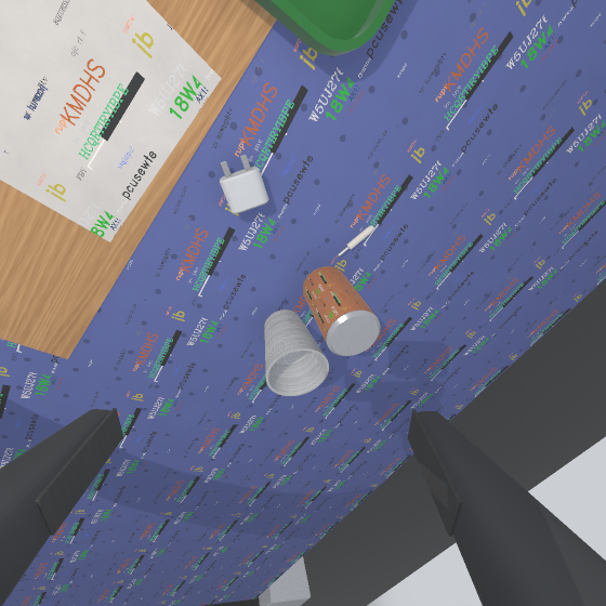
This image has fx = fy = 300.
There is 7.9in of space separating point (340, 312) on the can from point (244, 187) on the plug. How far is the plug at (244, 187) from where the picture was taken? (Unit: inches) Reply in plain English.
The camera sees the plug at (244, 187) at a depth of 14.9in.
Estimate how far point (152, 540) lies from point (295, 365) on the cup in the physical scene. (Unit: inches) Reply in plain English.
The 3D distance between point (295, 365) on the cup and point (152, 540) comes to 30in.
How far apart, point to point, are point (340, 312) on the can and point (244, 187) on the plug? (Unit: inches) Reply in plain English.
In the real scene, point (340, 312) on the can and point (244, 187) on the plug are separated by 7.9in, point to point.
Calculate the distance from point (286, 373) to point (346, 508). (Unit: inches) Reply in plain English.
In the real scene, point (286, 373) and point (346, 508) are separated by 32in, point to point.
